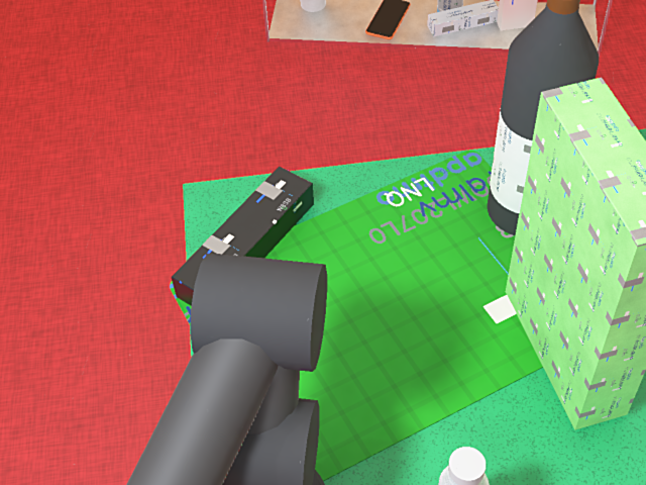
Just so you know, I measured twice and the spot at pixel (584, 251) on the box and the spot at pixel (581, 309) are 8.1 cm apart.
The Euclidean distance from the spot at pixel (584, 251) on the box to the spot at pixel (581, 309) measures 8.1 cm.
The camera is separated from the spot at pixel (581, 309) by 109.1 cm.
